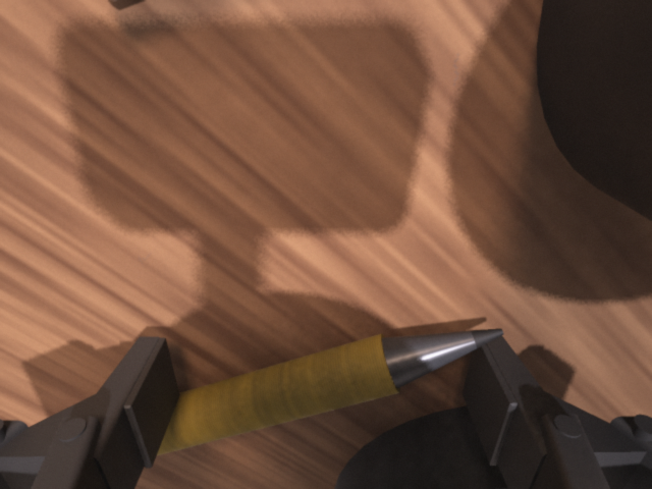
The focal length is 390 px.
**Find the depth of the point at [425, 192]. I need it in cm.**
It's about 8.5 centimetres away.

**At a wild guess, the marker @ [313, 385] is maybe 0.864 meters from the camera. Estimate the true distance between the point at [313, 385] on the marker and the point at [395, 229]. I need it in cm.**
The distance is about 4.3 centimetres.

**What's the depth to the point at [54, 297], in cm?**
Close to 10.1 centimetres.

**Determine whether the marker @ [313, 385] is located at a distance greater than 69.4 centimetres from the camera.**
No.

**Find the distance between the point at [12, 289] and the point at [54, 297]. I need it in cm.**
The distance is about 1 centimetre.

